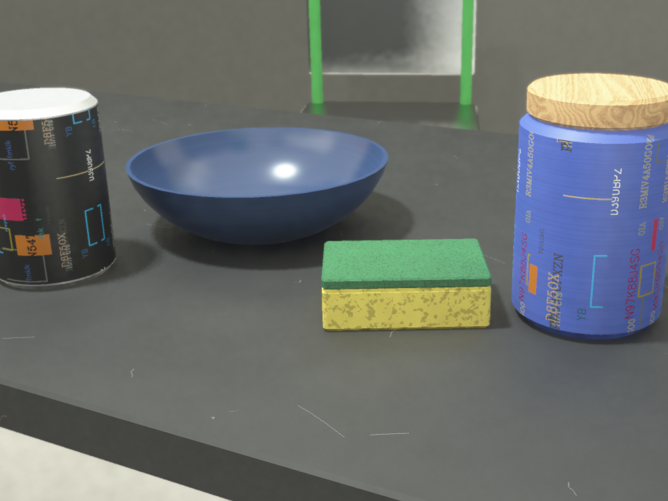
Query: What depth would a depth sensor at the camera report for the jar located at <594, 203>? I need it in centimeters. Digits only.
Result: 44.1
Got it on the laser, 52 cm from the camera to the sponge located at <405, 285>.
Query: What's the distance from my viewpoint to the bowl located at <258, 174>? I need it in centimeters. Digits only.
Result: 77.1
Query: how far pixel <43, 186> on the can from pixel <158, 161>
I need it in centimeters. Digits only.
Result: 16.3
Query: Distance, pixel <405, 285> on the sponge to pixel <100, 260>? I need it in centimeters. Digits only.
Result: 22
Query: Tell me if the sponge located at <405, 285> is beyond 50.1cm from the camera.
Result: yes
